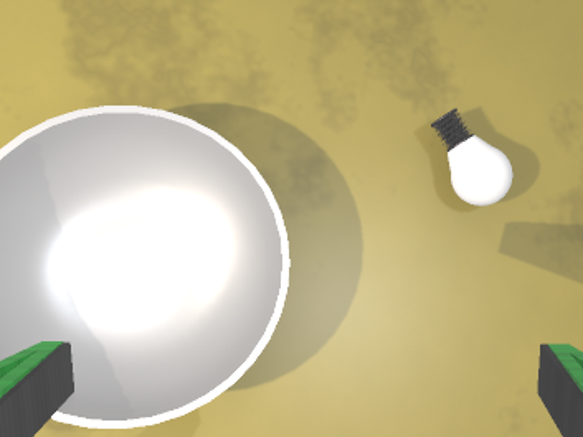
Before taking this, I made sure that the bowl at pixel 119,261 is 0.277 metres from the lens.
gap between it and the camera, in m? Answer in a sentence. The stated value is 0.277 metres.
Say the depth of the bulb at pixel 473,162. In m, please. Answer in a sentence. The camera is 0.294 metres from the bulb at pixel 473,162.
